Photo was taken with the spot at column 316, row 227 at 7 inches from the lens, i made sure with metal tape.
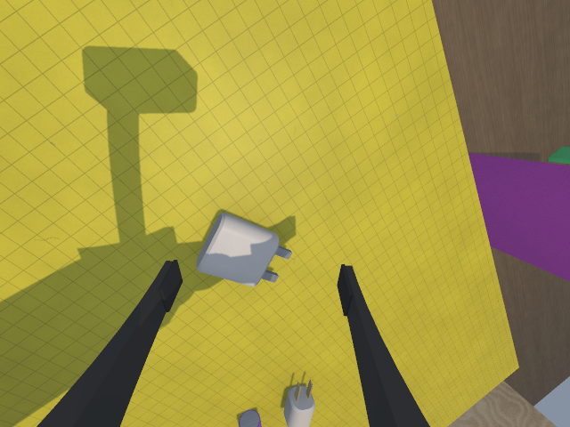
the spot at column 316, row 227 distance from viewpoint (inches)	7
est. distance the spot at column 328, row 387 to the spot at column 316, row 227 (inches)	7
